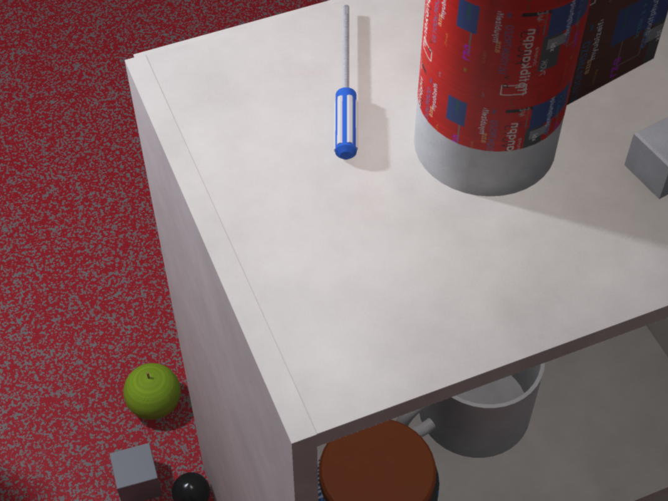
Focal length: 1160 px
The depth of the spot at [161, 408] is 1241 millimeters.
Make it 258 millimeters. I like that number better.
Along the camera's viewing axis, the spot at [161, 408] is 1241 millimeters out.
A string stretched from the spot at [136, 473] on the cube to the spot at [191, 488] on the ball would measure 59 millimeters.
